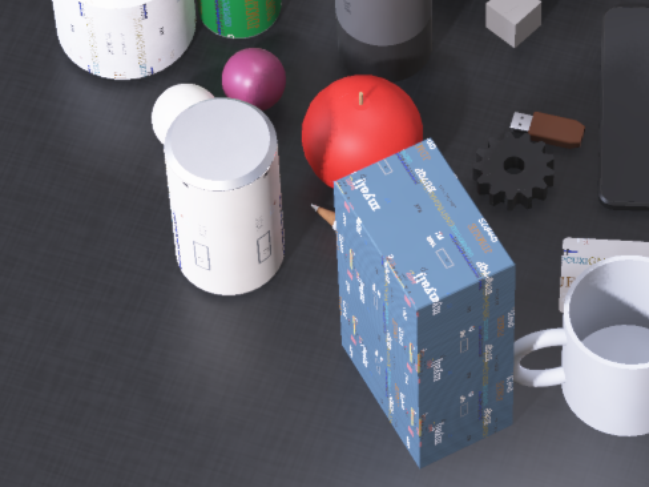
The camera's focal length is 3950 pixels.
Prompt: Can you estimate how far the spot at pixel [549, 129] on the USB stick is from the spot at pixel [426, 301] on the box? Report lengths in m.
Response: approximately 0.3 meters

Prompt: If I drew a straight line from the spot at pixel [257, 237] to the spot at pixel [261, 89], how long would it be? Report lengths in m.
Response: approximately 0.13 meters

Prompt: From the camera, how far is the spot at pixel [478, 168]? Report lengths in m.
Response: approximately 2.42 meters

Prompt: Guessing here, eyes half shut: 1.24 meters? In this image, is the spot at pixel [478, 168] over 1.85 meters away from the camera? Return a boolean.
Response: true

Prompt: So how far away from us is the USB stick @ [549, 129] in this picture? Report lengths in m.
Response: approximately 2.44 meters

